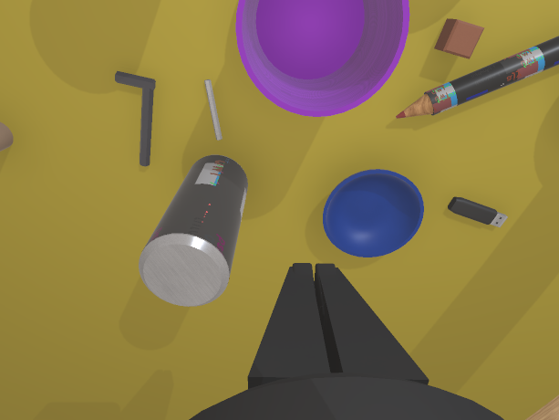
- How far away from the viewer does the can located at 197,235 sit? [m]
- About 0.208 meters
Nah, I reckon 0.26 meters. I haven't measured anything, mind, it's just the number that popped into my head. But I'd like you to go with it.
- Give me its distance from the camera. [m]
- About 0.208 meters
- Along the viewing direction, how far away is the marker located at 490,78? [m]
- About 0.271 meters
